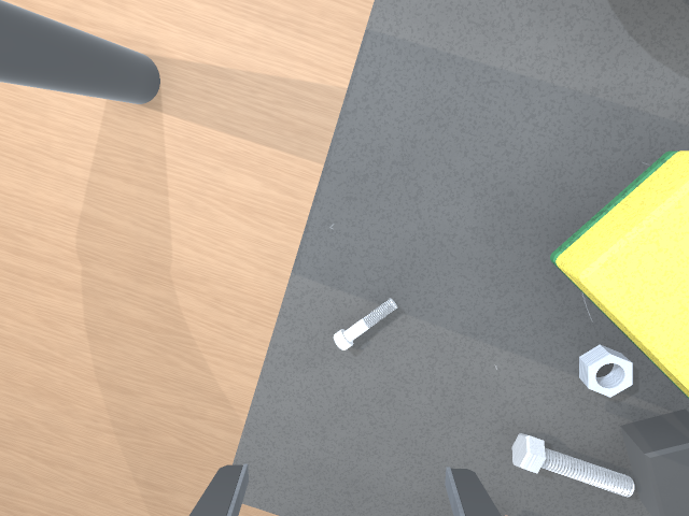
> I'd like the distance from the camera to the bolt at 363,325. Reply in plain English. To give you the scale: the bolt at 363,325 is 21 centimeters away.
The distance between the lens and the bolt at 363,325 is 21 centimeters.
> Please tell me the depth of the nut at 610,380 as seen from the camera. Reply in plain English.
The distance between the lens and the nut at 610,380 is 21.1 centimeters.
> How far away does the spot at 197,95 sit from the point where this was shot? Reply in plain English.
In camera coordinates, the spot at 197,95 has a depth of 81.8 centimeters.
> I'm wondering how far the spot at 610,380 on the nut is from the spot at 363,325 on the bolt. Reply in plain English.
Straight-line distance, the spot at 363,325 on the bolt to the spot at 610,380 on the nut: 11.9 centimeters.
